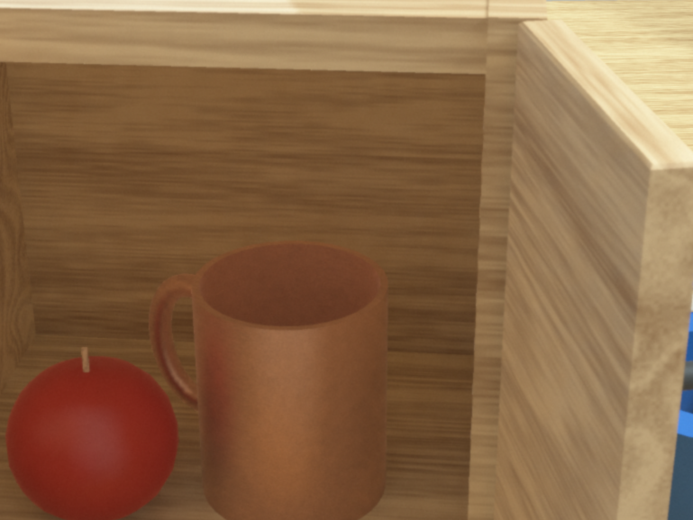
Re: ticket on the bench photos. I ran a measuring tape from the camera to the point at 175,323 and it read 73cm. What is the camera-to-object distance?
73cm.

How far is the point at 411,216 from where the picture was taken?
69.2cm.

